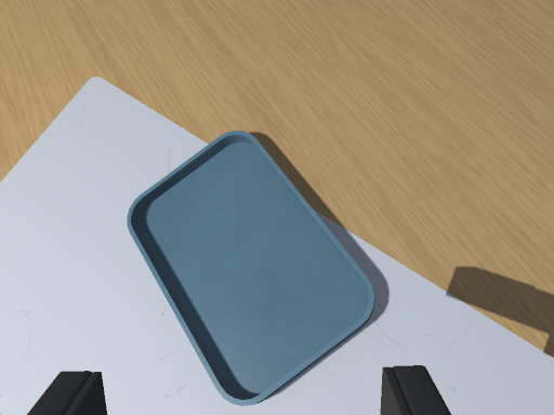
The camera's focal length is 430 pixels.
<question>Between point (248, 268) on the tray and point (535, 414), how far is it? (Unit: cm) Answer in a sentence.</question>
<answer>The 3D distance between point (248, 268) on the tray and point (535, 414) comes to 19.1 cm.</answer>
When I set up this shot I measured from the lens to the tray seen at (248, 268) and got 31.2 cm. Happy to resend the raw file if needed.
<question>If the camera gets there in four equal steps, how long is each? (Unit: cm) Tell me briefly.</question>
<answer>That would be 7.8 cm.</answer>
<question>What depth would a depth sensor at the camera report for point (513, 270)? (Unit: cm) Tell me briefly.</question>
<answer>The range from the camera to point (513, 270) is 27.5 cm.</answer>
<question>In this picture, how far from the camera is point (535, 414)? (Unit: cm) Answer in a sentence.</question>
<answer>Relative to the camera, point (535, 414) sits at a depth of 24.7 cm.</answer>
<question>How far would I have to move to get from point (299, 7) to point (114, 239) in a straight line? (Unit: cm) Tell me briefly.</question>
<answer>From point (299, 7) to point (114, 239) it is 25.9 cm.</answer>
